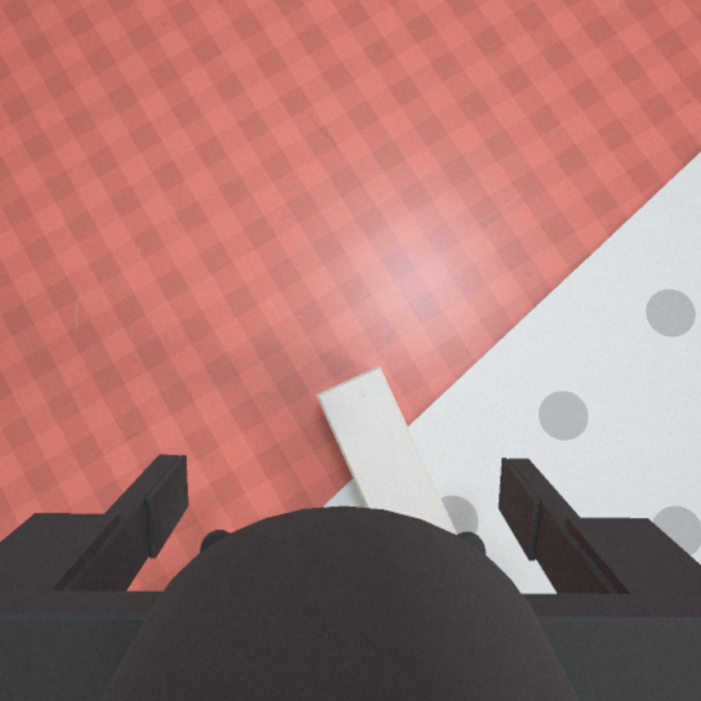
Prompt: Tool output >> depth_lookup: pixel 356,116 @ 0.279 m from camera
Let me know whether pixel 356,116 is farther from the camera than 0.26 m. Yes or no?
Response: Yes.

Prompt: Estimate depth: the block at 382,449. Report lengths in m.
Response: 0.227 m.

